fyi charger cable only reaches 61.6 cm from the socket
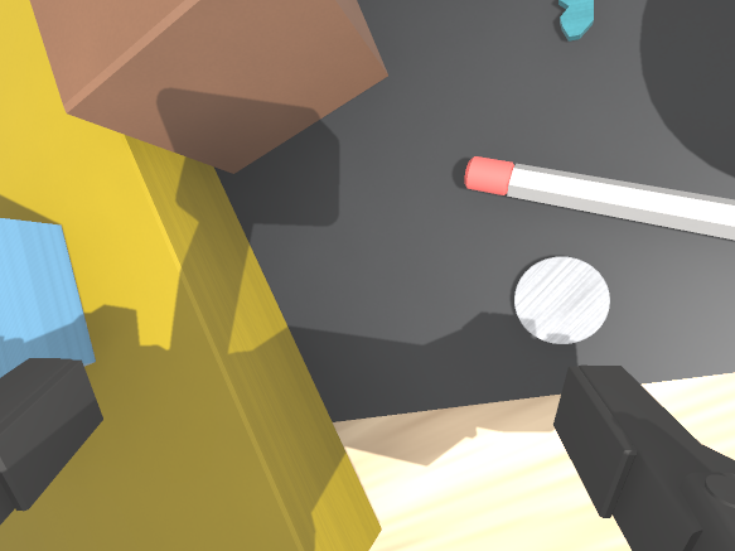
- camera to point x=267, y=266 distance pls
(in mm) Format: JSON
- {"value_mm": 142}
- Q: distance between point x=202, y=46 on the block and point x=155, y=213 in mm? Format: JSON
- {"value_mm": 44}
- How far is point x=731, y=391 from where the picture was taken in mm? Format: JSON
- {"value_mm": 94}
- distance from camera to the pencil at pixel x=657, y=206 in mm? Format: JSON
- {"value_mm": 93}
